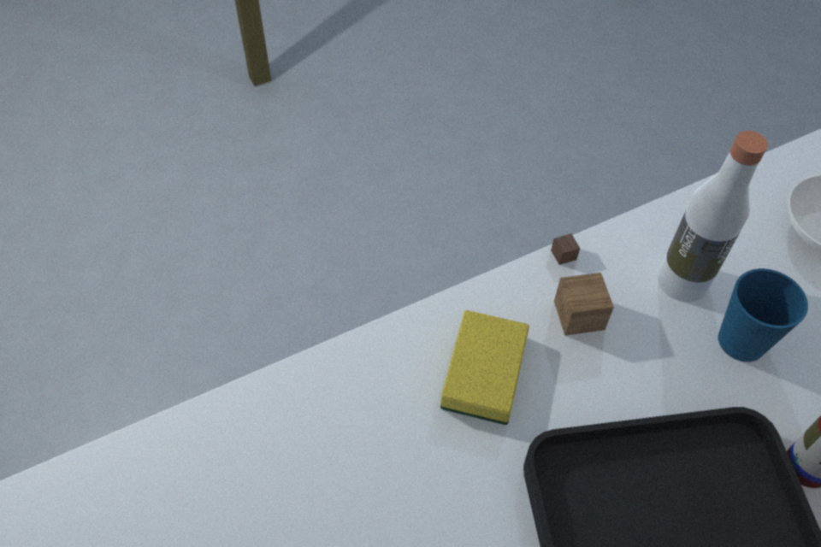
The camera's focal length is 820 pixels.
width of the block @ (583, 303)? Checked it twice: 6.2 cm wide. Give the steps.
Physical span ≈ 6.2 cm (given)
No estimate is needed, so the answer is 6.2 cm.
